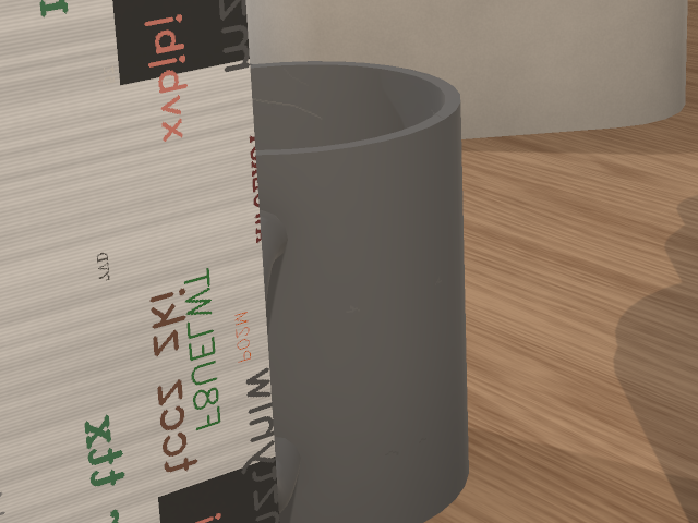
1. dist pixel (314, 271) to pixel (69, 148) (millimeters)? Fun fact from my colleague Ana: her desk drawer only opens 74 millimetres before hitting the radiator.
Around 137 millimetres.
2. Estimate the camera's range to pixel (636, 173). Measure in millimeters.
It's roughly 553 millimetres from the lens.
